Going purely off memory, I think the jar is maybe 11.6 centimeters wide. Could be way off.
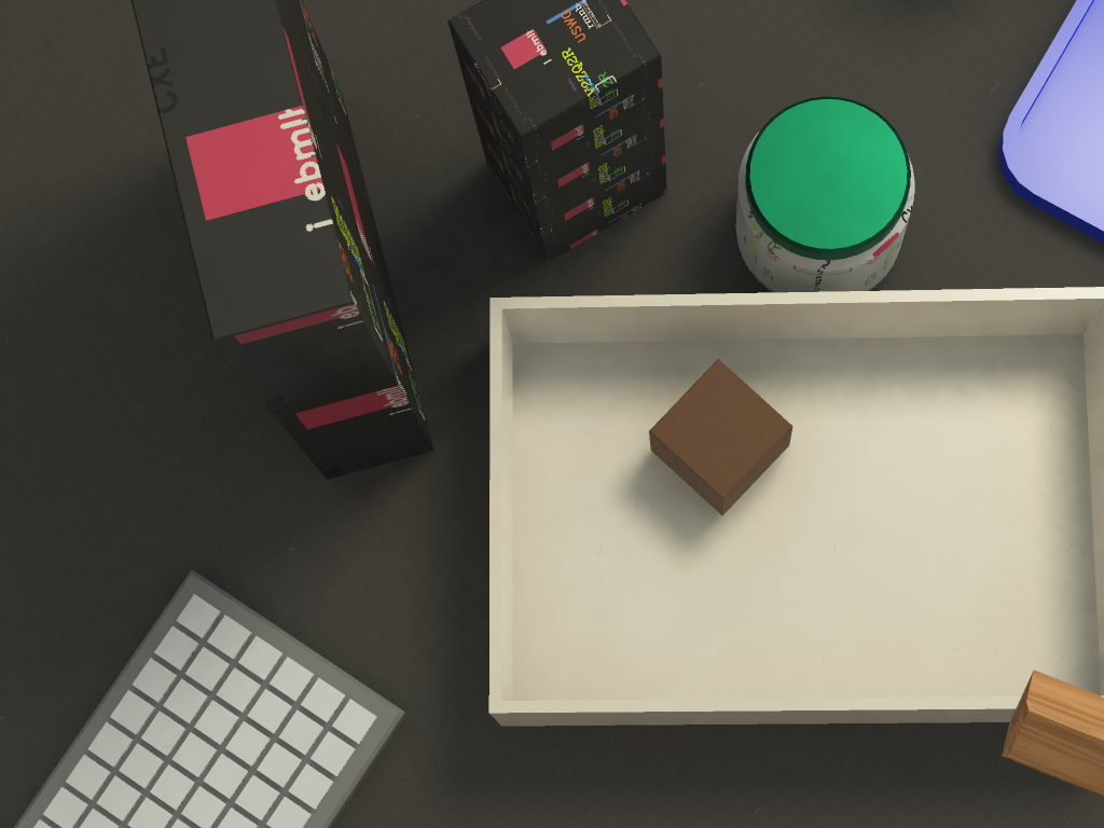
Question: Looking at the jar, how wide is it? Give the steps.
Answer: Depth ≈ 117.3 cm
Opposite edges: (737, 194), (913, 194)
Span in pixels = 913 - 737 = 176 px
Focal length ≈ 2450 px
Physical span = depth * span in pixels / focal length = 117.3 * 176 / 2450 = 8.4 cm
